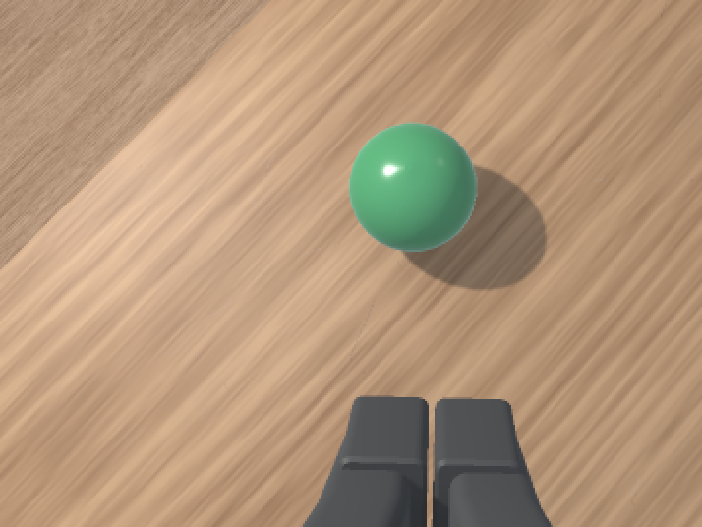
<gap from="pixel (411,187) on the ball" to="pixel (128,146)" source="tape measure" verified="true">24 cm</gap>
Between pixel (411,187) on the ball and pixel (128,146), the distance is 24 cm.
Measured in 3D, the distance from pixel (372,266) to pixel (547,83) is 19 cm.
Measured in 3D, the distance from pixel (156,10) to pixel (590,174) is 125 cm.
